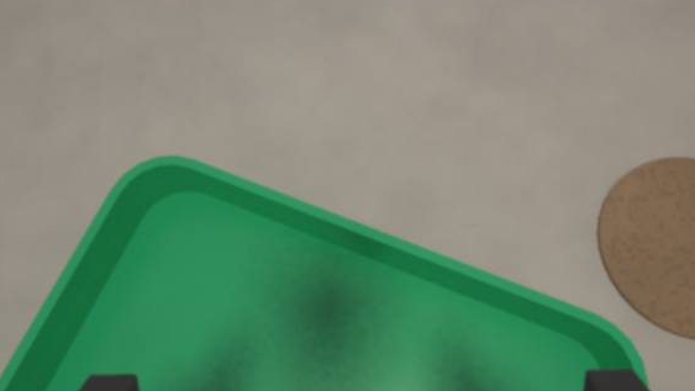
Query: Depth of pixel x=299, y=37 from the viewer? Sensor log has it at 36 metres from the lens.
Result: It looks closer to 0.393 metres, so I'd double-check that 36 metres.
